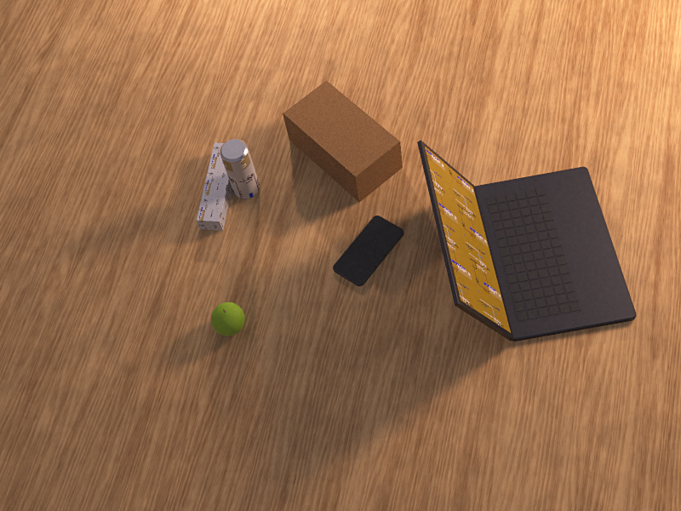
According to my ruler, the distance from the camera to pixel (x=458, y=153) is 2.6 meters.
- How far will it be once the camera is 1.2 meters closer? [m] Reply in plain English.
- That comes to 1.4 meters.
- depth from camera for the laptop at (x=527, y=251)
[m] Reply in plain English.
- The camera is 2.4 meters from the laptop at (x=527, y=251).
